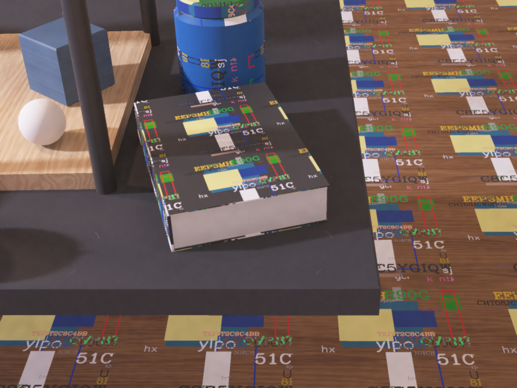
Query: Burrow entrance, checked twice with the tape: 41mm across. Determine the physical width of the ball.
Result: About 40mm
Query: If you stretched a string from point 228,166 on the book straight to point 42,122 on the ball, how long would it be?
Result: About 174mm
